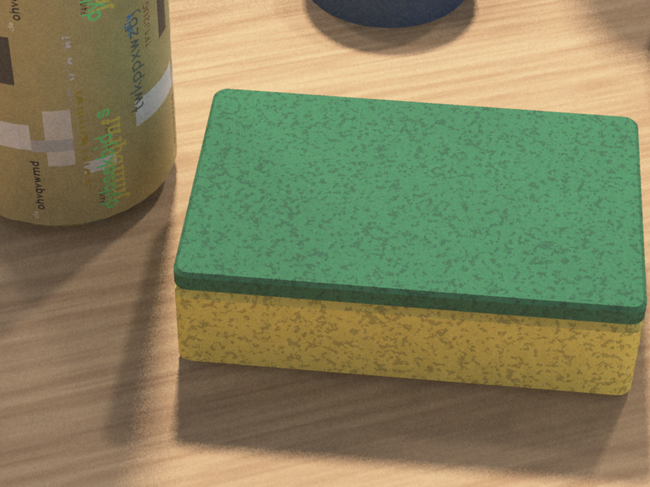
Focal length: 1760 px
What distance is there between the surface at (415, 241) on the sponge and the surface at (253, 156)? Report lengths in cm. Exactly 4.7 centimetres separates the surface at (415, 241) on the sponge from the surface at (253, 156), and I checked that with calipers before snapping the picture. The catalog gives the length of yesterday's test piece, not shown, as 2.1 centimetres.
4.7 cm
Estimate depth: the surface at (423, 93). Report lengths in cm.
47.8 cm
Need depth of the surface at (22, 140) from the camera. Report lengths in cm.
41.2 cm
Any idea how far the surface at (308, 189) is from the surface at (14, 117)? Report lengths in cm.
7 cm
